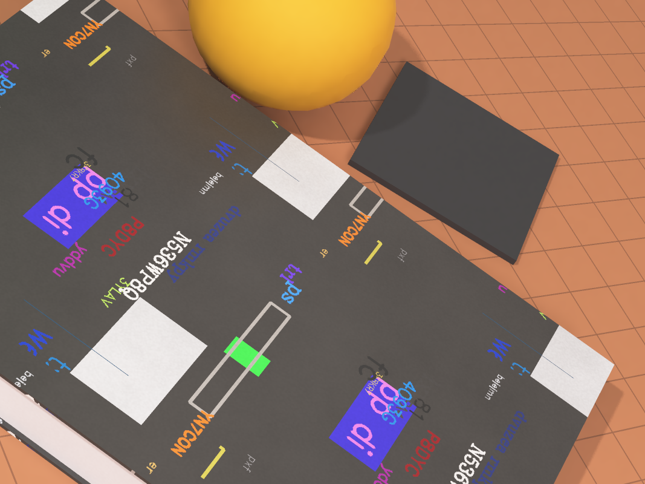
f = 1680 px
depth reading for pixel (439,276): 19.5 in.
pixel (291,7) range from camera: 19.5 in.
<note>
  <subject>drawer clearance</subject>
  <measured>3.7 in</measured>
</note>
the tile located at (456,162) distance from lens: 21.9 in.
